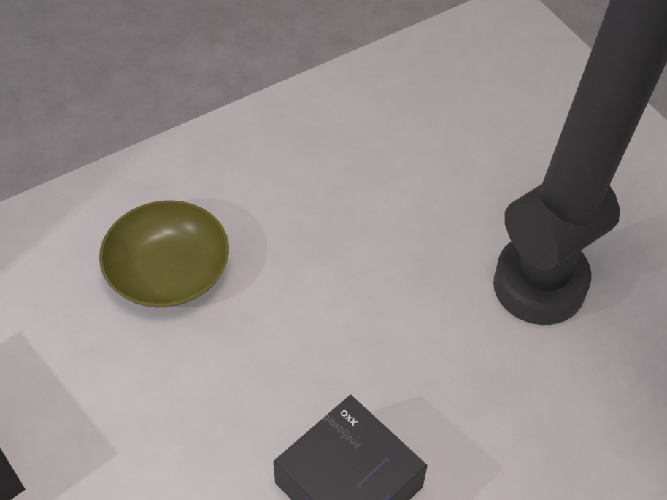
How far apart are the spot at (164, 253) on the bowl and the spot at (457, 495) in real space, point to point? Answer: About 37.2 cm apart.
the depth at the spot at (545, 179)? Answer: About 87.2 cm from the camera.
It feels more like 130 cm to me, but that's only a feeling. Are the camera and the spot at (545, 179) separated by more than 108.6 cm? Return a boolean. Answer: false
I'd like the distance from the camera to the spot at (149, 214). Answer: The camera is 103 cm from the spot at (149, 214).
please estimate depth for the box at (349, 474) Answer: About 84.3 cm.
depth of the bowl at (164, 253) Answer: Estimated at 102.5 cm.
